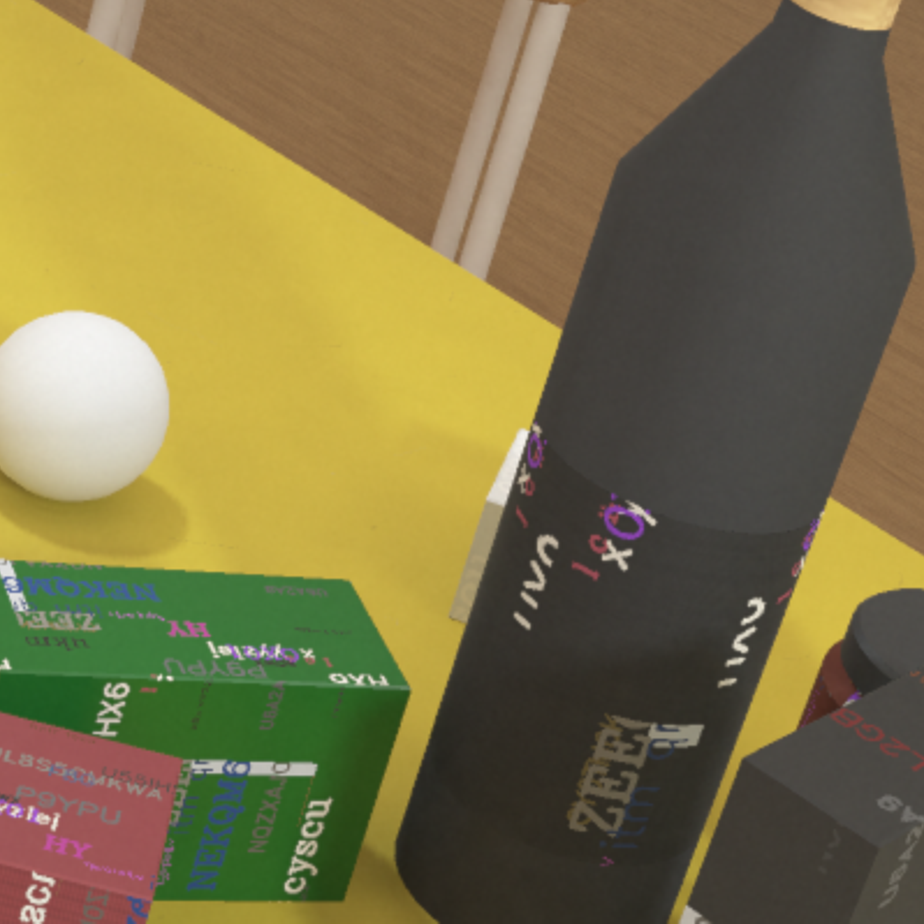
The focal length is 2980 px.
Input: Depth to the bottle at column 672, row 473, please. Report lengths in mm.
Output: 818
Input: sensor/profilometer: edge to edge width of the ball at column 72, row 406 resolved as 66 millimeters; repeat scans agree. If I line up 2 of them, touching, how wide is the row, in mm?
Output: 132
